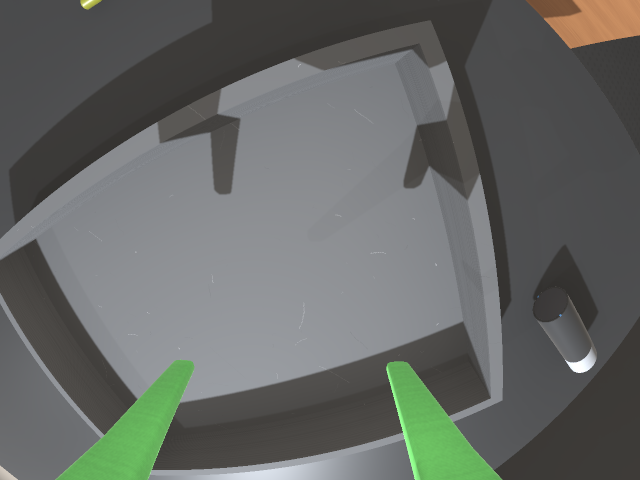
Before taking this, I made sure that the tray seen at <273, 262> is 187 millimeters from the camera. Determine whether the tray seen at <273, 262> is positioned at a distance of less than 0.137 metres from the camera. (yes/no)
no
